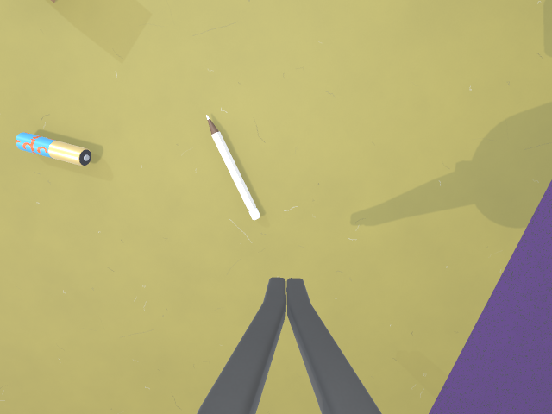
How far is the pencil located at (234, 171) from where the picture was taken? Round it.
22 centimetres
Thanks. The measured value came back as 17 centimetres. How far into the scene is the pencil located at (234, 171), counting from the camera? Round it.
17 centimetres
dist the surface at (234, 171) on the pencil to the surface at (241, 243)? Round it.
5 centimetres
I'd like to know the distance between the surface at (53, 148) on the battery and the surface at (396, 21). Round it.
21 centimetres
